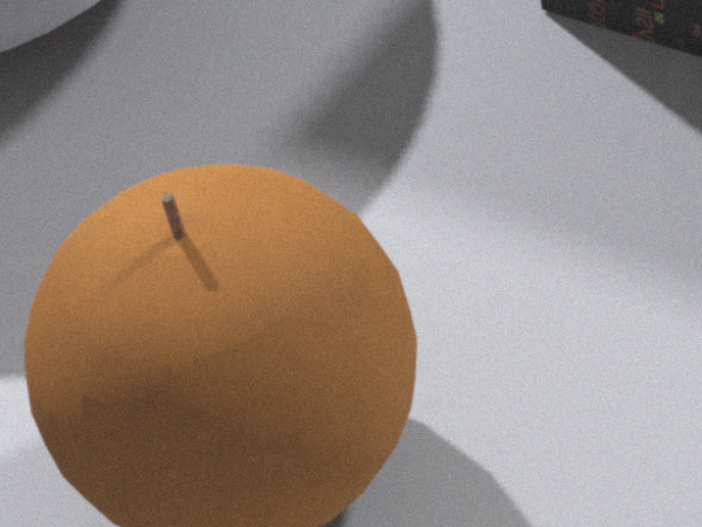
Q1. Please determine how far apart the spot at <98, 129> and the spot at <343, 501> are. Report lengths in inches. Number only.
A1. 6.1

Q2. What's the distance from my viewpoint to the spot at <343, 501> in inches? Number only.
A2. 18.6

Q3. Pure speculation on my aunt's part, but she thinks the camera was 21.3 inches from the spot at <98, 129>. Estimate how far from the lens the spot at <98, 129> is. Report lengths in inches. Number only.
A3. 23.3

